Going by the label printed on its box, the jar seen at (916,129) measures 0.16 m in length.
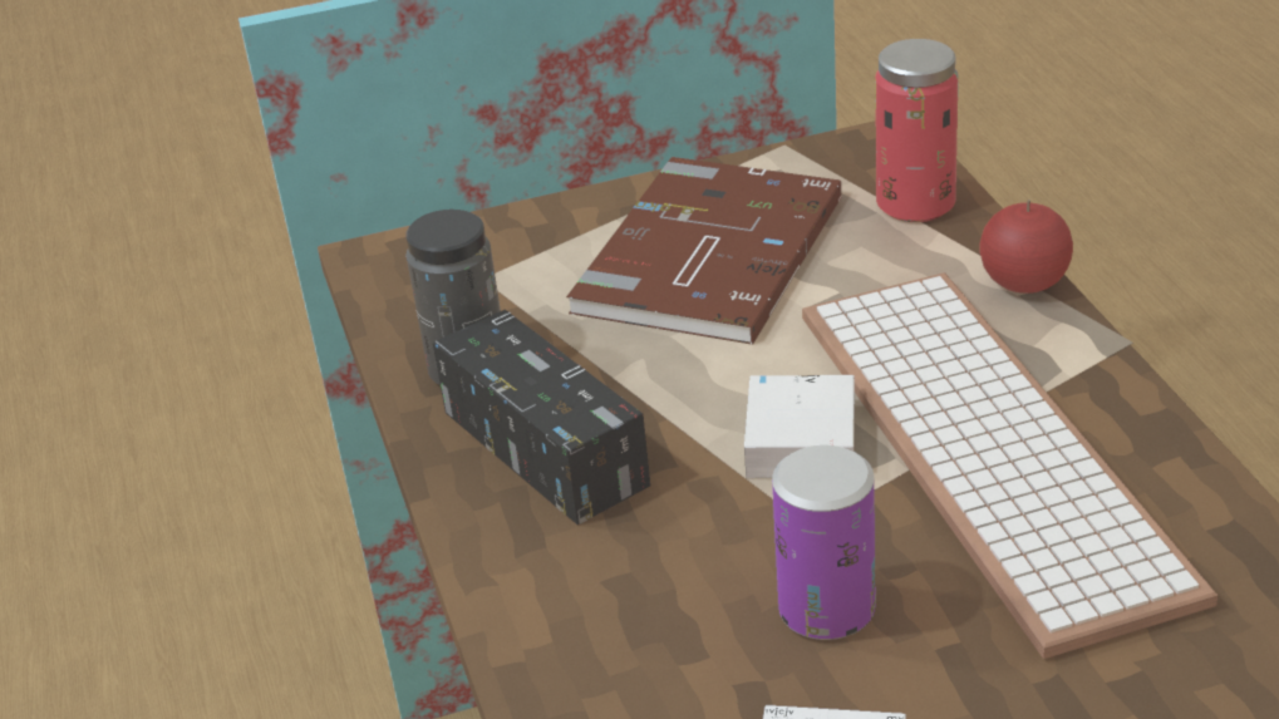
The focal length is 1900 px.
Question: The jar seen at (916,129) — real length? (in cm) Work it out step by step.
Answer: Physical size = 16.0 cm (from the question)
No estimate is needed, so the answer is 16.0 cm.
